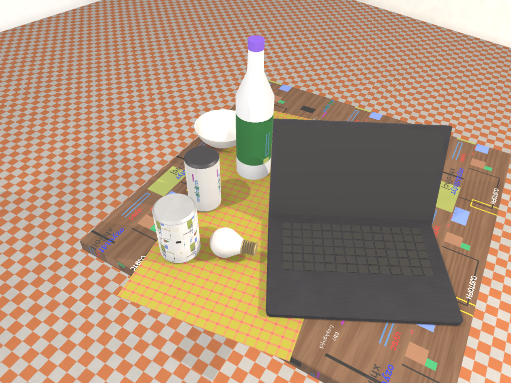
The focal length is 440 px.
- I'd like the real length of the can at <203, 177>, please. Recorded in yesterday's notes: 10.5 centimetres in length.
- 10.5 centimetres end to end.
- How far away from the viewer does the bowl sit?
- The depth is 86.6 centimetres.
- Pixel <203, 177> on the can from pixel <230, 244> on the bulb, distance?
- Straight line: 11.1 centimetres.
